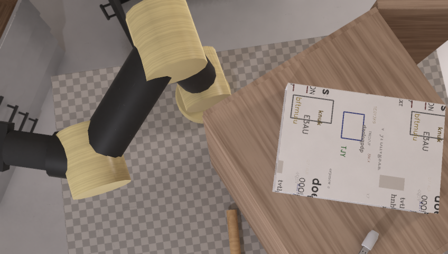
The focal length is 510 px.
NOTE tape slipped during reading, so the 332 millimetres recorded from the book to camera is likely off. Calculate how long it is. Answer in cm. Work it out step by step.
Distance from the camera ≈ 63.1 cm
Opposite edges: (279, 137), (441, 160)
Apparent span = √((441 − 279)² + (160 − 137)²) = 164 px
True span = distance from the camera × apparent span / focal length = 63.1 × 164 / 510 = 20.3 cm
